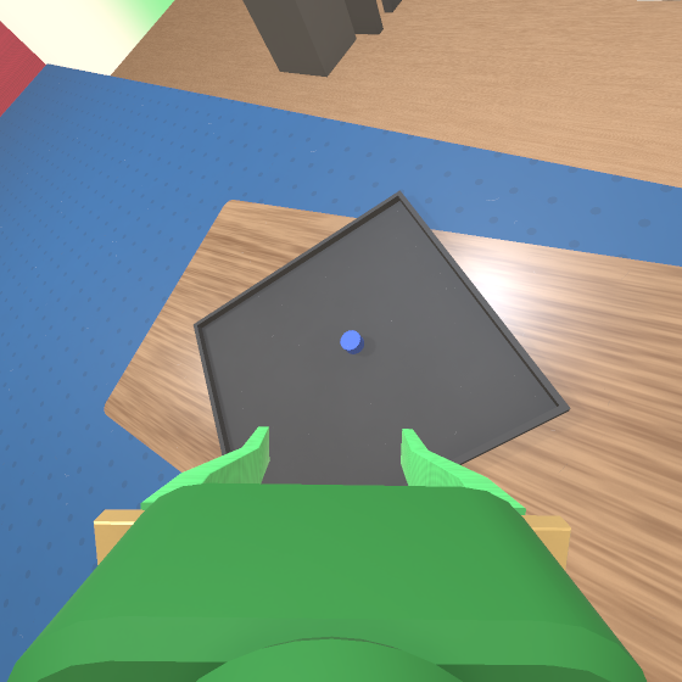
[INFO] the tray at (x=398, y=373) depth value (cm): 33.3
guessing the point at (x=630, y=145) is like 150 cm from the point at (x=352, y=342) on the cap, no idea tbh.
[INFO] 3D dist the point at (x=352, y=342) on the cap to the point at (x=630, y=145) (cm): 157.7
